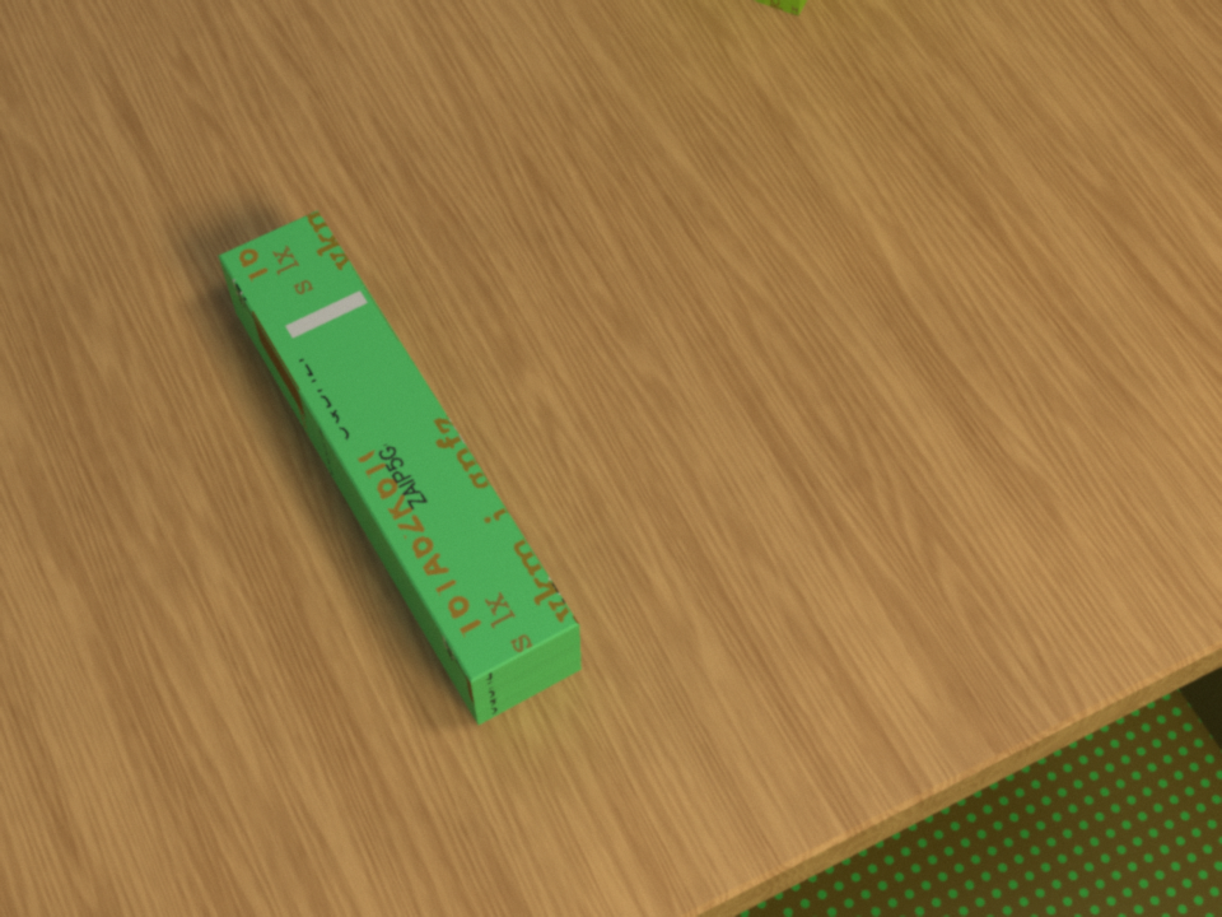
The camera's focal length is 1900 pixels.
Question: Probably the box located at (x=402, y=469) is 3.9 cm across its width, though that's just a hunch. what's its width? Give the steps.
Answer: Distance ≈ 66.7 cm
Edge pixels: (344, 495), (456, 429)
Apparent size = √((456 − 344)² + (495 − 429)²) = 130 px
True size = distance × apparent size ÷ focal length = 66.7 × 130 ÷ 1900 = 4.6 cm
